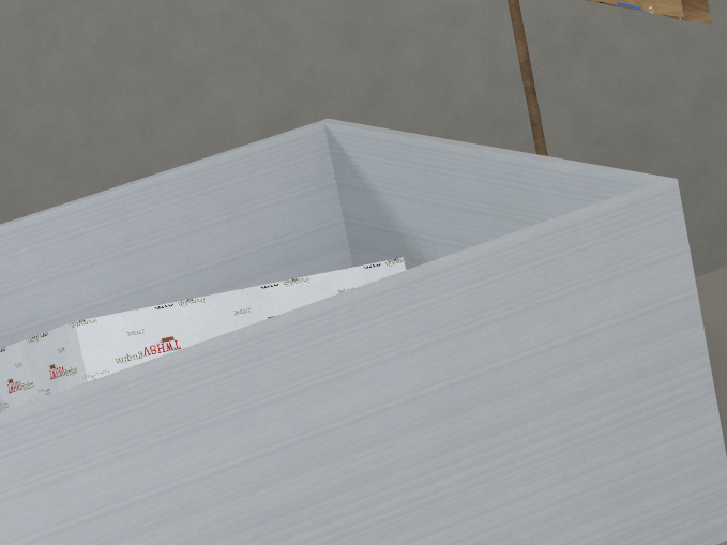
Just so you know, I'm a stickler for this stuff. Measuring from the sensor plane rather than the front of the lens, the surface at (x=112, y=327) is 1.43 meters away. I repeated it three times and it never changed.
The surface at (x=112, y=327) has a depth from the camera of 1.43 meters.
